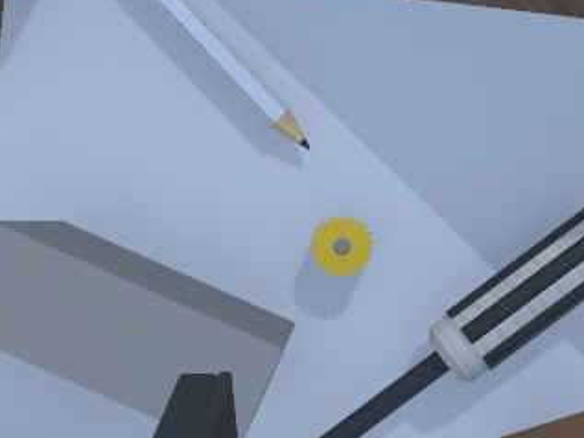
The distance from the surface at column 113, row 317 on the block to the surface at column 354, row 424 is 84 millimeters.
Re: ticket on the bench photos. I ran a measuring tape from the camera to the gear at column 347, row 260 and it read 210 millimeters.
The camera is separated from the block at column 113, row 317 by 183 millimeters.
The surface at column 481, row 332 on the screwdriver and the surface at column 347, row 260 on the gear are 47 millimeters apart.
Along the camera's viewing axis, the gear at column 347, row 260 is 210 millimeters out.
